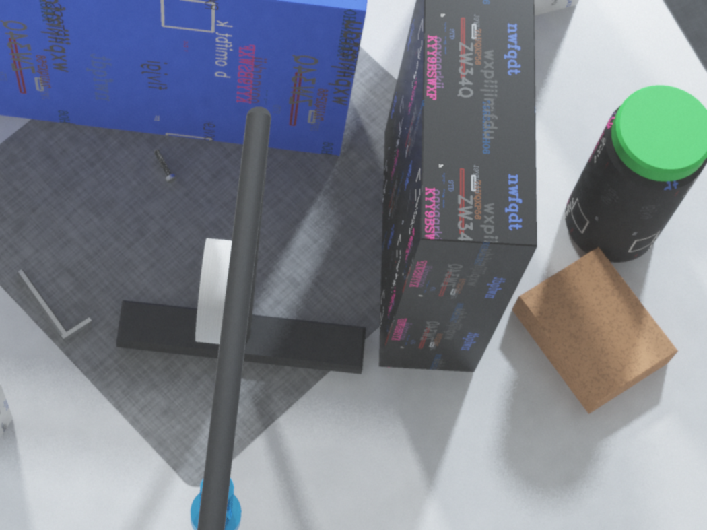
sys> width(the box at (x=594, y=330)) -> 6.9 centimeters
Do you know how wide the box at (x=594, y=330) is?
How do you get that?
Physical size ≈ 6.9 cm, as given
There's nothing to calculate: the width is 6.9 cm.
